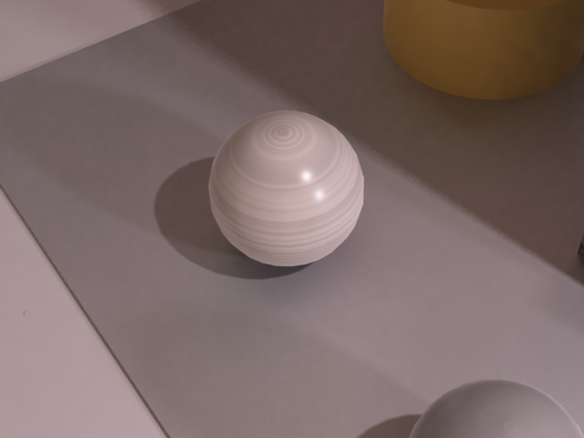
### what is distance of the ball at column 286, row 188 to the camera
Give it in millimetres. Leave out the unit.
334

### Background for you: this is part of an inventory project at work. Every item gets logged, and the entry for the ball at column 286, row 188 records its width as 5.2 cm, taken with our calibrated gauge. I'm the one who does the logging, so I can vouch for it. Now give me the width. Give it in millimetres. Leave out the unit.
52

